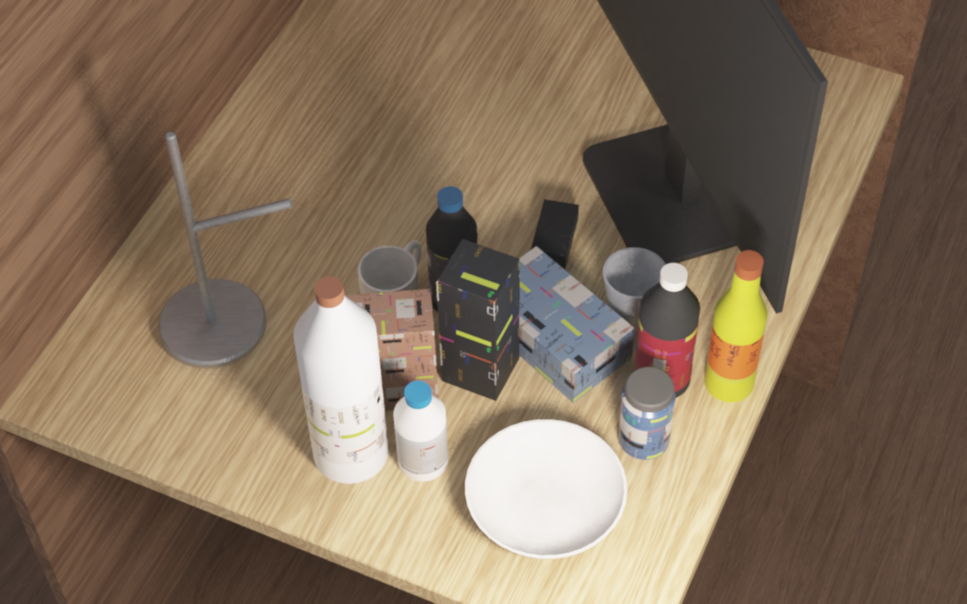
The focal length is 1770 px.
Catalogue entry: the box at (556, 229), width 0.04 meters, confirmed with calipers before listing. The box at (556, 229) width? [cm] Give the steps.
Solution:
Actual span ≈ 4.0 cm, as given
Answer: 4.0 cm
